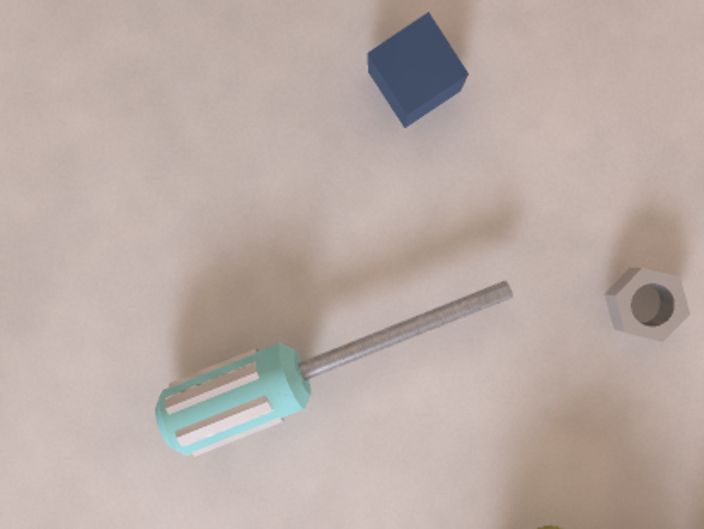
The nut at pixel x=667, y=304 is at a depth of 20.4 centimetres.
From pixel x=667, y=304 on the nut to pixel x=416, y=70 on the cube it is 10 centimetres.
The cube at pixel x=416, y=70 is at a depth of 19.2 centimetres.
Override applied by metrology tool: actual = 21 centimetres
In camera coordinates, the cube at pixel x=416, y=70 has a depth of 21 centimetres.
